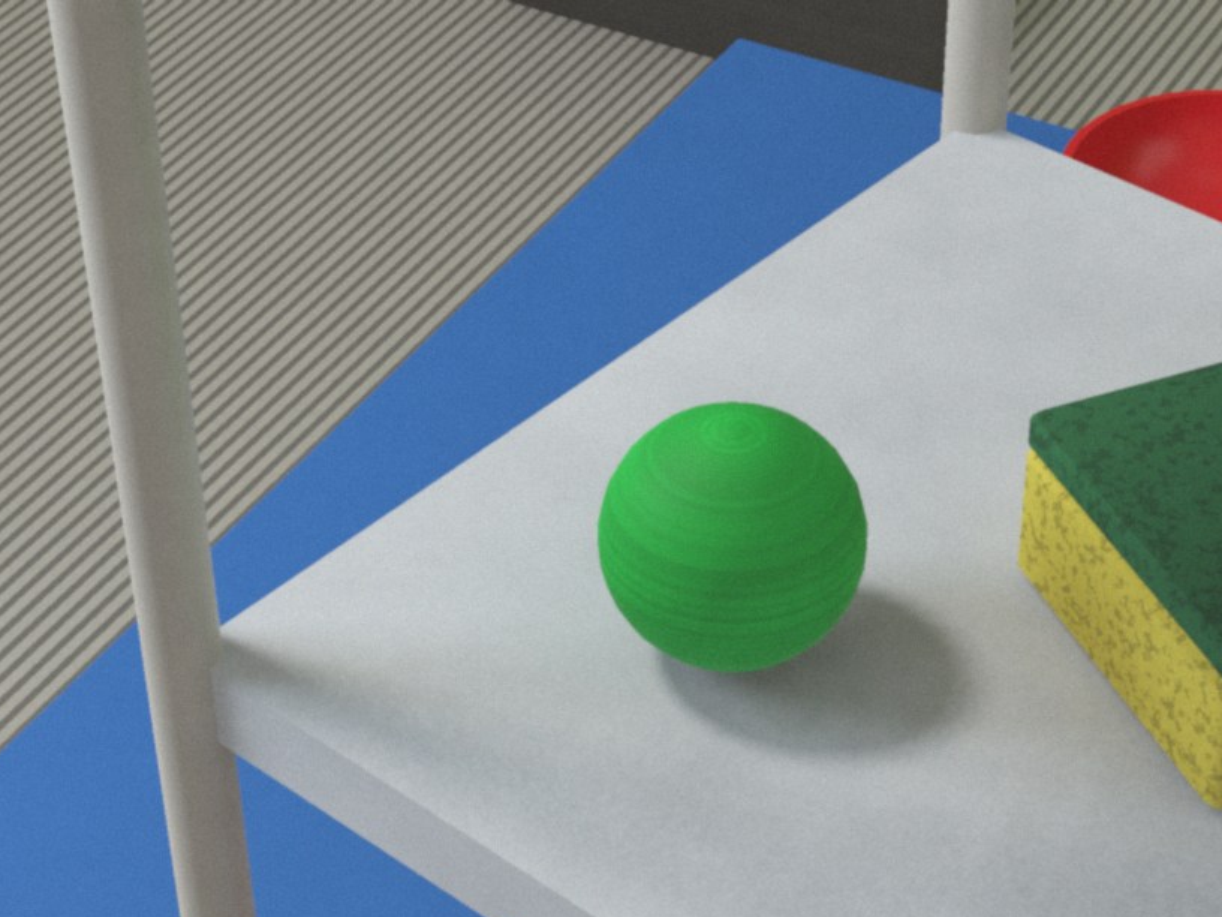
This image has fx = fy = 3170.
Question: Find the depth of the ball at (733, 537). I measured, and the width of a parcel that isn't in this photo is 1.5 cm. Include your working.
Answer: True span ≈ 4.2 cm
Edges: (598, 537), (866, 537)
Span in the image = 866 - 598 = 268 px
Depth = focal length * true span / span in the image = 3170 * 4.2 / 268 = 49.7 cm
